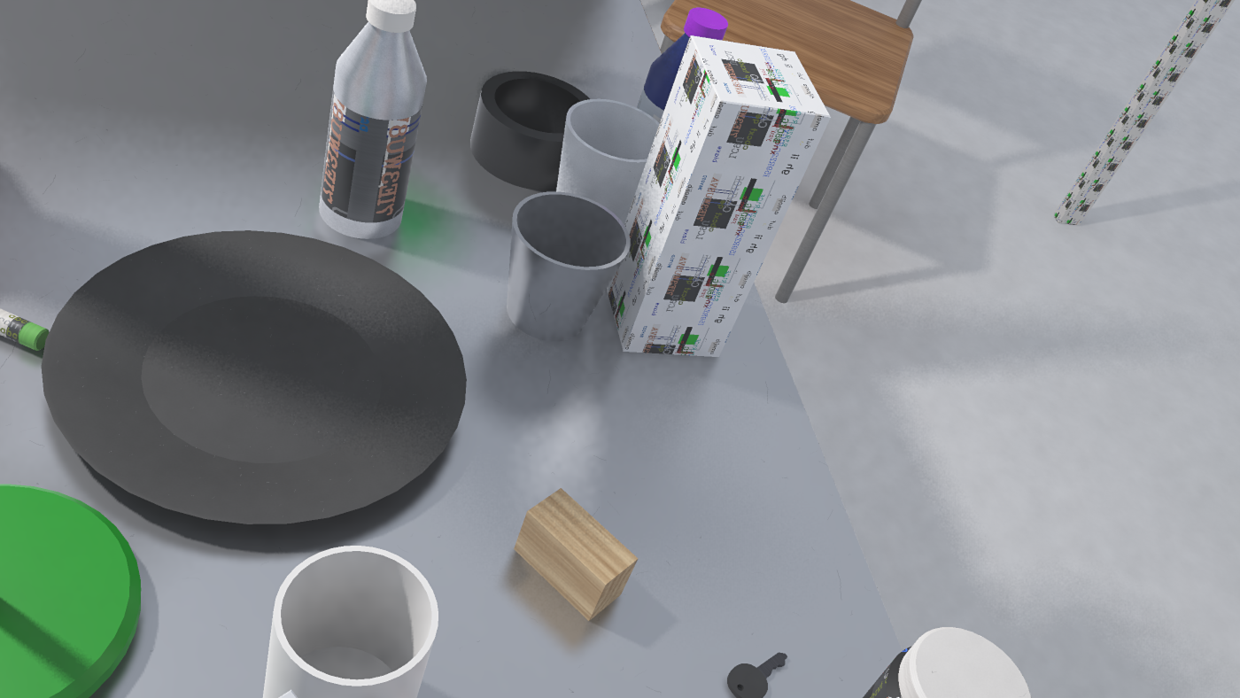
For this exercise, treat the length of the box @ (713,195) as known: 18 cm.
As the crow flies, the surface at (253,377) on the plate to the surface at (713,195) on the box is 25 cm.
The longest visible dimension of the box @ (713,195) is 18 cm.
